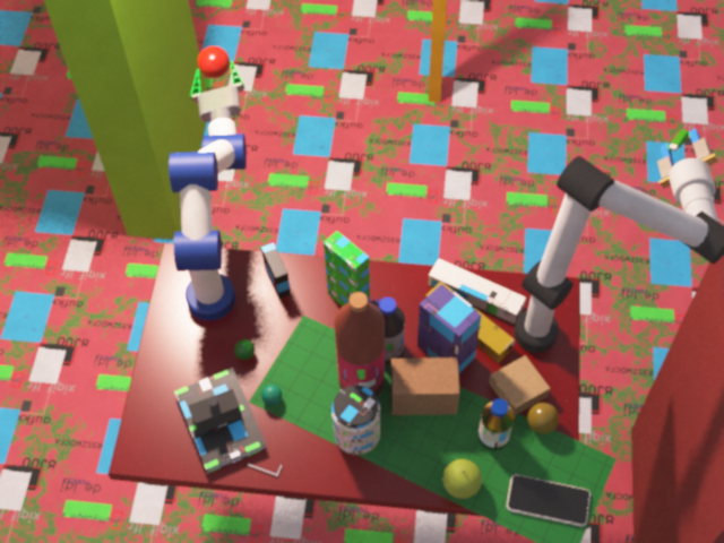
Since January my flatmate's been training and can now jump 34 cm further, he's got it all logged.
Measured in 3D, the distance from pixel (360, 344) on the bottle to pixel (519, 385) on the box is 35 cm.
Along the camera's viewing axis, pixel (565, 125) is 337 cm out.
